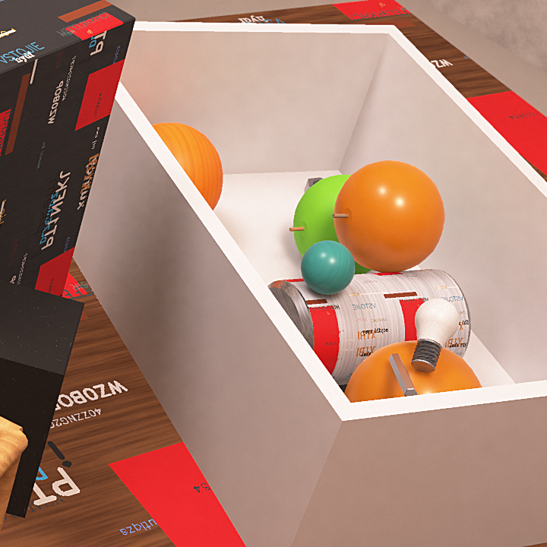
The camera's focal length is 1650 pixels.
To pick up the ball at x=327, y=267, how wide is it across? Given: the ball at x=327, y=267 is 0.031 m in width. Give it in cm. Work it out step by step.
True size = 3.1 cm (from the question)
No estimate is needed, so the answer is 3.1 cm.
